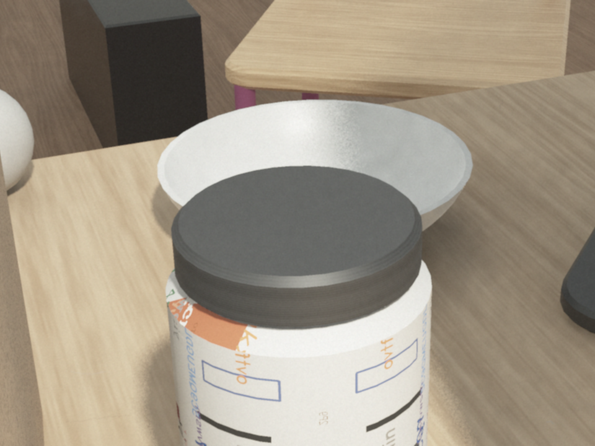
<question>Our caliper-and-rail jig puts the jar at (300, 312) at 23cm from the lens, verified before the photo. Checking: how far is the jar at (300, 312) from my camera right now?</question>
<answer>23cm</answer>
